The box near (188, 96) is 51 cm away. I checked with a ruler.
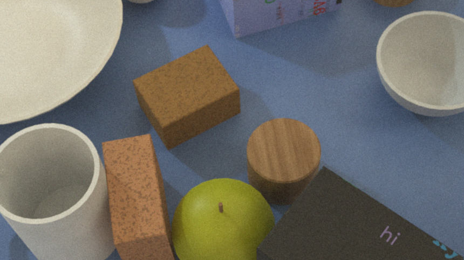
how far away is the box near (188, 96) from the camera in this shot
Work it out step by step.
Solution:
Depth ≈ 51.0 cm, as given
There's nothing to calculate: the depth is 51.0 cm.
